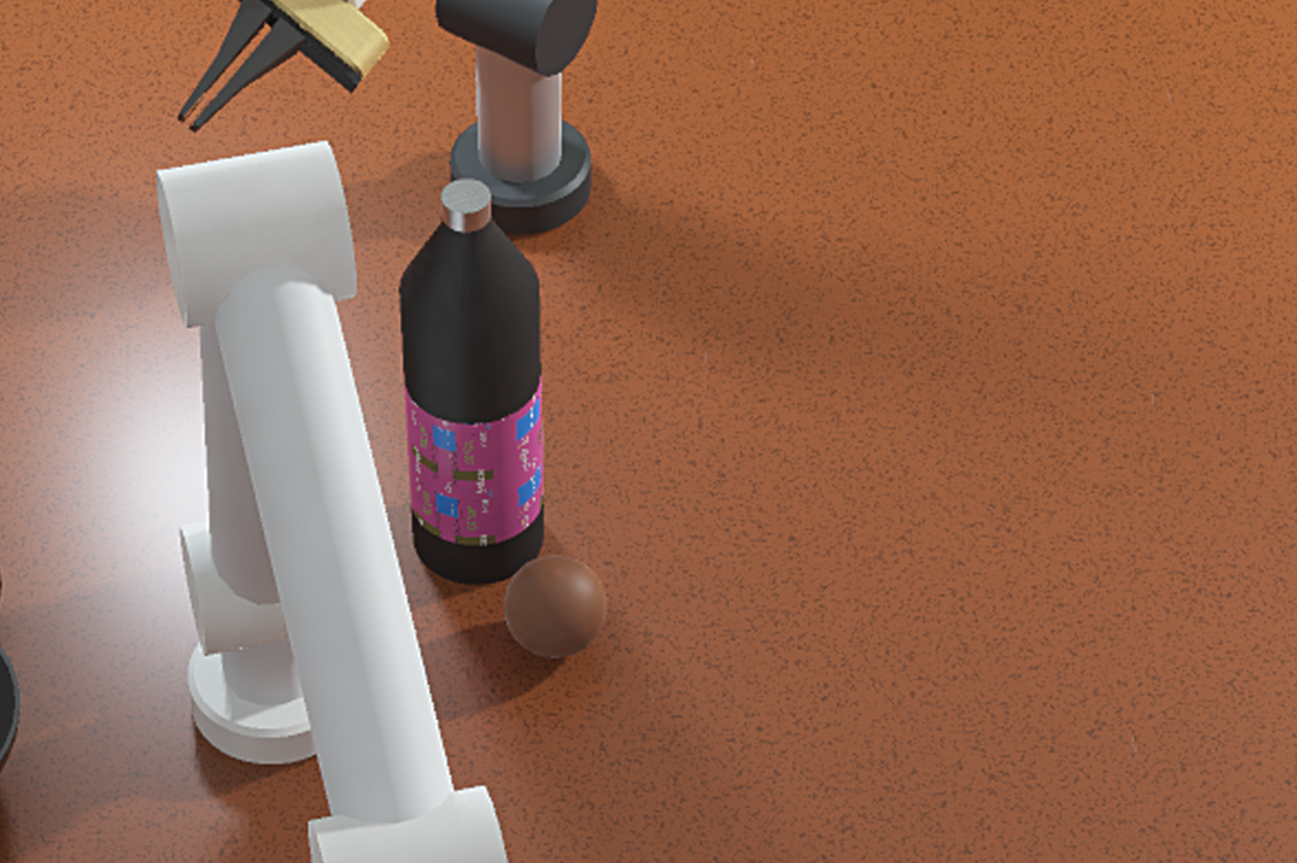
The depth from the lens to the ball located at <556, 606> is 2.47 m.
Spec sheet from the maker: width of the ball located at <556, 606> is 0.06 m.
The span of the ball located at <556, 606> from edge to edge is 0.06 m.
